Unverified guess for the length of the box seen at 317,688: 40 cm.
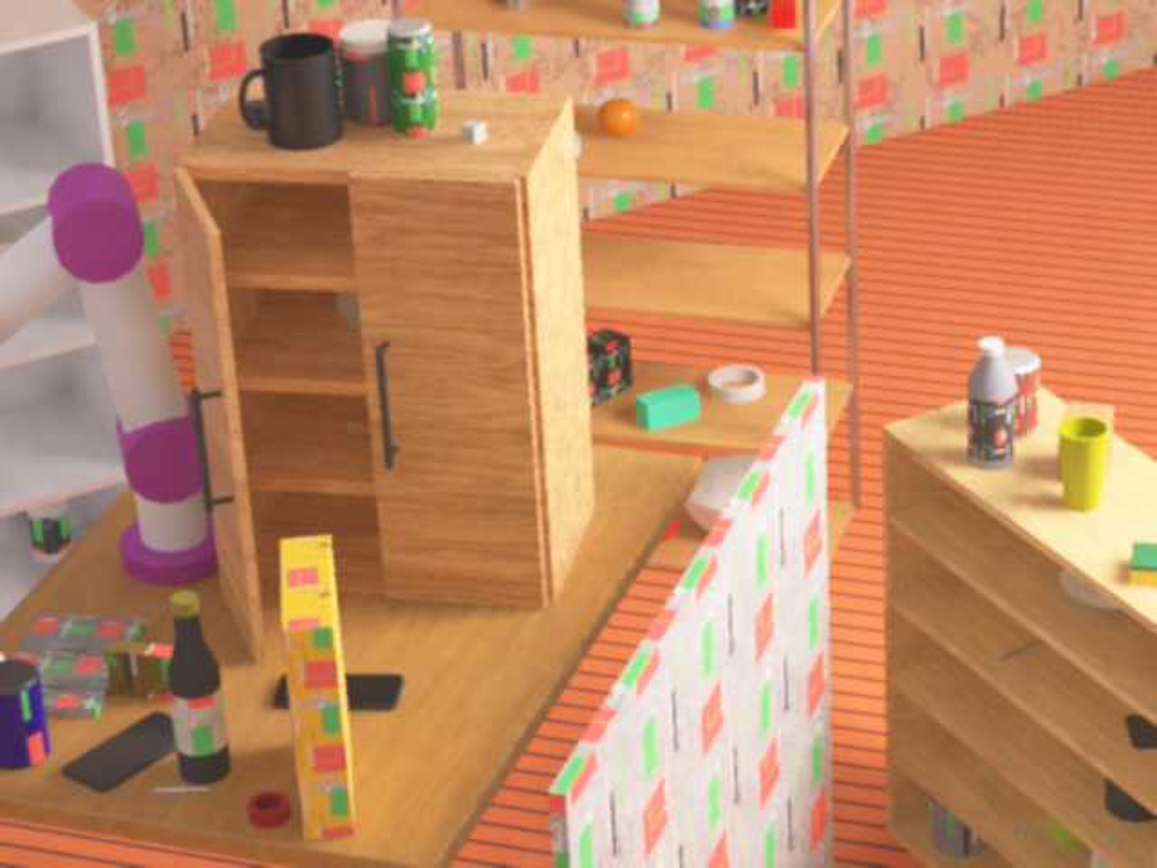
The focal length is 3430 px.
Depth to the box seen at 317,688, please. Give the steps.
True size ≈ 33.4 cm
Edges: (301, 537), (331, 836)
Size in pixels = √((331 - 301)² + (836 - 537)²) = 301 px
Distance = focal length × true size / size in pixels = 3430 × 33.4 / 301 = 380.6 cm
